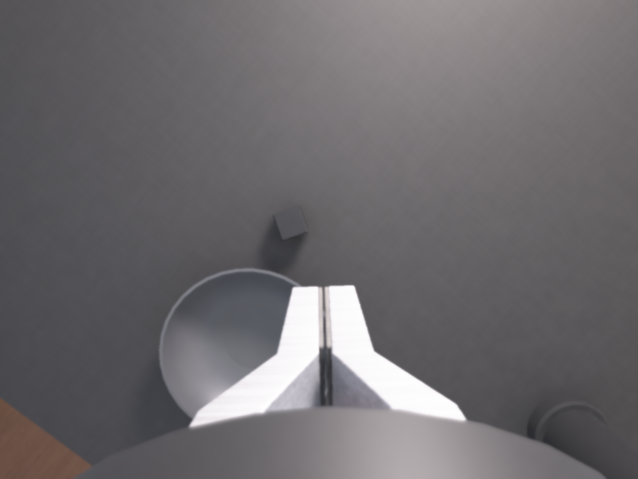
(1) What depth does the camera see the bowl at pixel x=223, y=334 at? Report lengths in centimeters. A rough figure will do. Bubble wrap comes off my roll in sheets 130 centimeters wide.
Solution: 45
